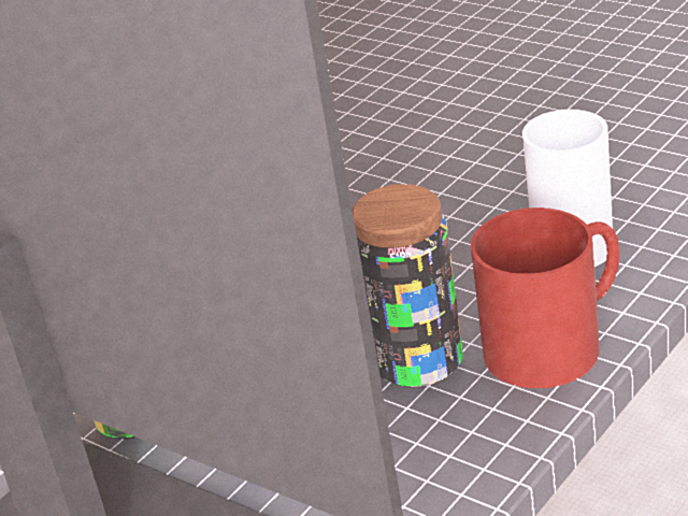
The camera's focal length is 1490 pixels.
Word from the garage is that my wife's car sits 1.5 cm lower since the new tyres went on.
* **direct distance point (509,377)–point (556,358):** 4.1 cm
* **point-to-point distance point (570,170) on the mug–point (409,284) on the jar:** 18.3 cm
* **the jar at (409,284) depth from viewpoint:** 104.3 cm
